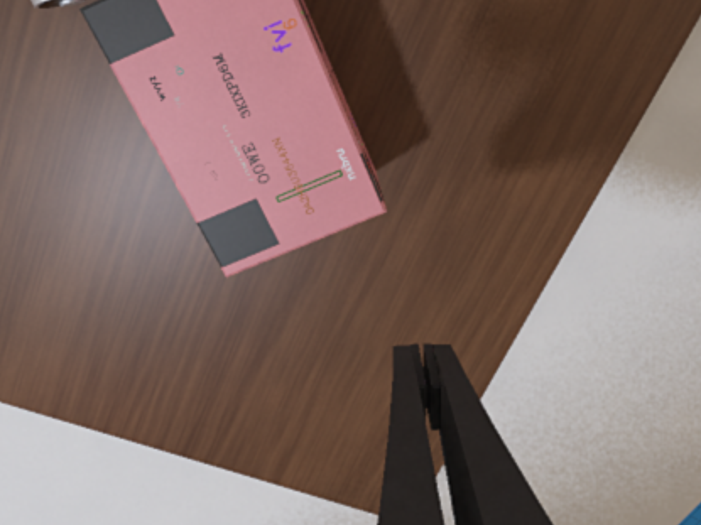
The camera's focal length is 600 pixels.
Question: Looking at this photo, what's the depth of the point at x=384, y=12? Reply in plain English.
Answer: The depth is 0.168 meters.

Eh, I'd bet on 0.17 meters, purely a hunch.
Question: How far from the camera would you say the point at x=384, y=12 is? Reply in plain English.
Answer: It's about 0.168 meters away.

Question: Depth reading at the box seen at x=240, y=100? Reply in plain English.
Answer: 0.136 meters or so.

